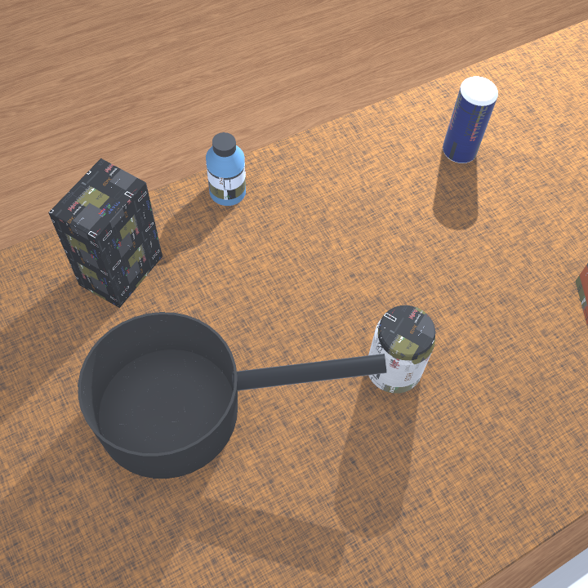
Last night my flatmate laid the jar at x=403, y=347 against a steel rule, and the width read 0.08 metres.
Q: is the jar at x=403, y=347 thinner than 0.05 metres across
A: no
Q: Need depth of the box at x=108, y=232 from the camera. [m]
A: 1.03 metres
